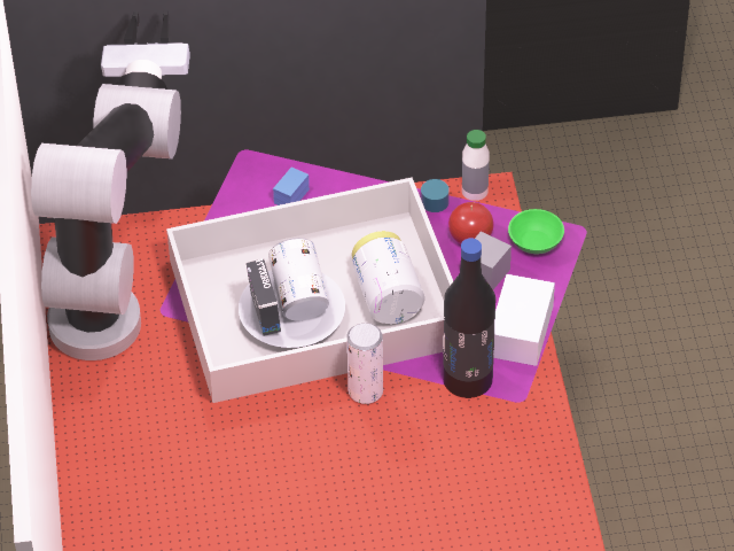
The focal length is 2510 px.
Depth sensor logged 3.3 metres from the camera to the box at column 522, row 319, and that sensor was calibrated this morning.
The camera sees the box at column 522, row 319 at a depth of 3.3 metres.
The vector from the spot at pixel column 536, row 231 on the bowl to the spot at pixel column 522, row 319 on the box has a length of 0.21 metres.
